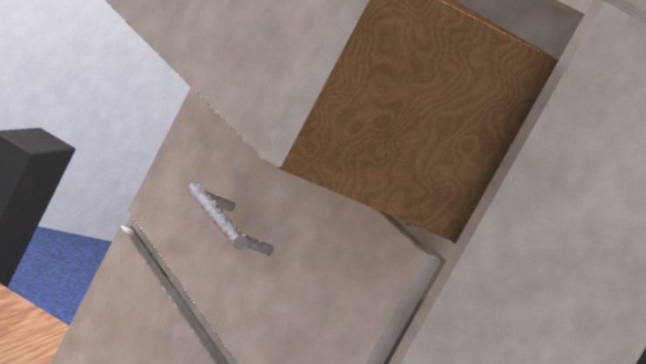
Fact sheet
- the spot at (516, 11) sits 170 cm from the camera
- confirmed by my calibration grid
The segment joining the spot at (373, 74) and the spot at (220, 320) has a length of 41.7 cm.
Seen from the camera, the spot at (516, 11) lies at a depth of 170 cm.
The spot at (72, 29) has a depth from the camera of 667.8 cm.
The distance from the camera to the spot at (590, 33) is 121.4 cm.
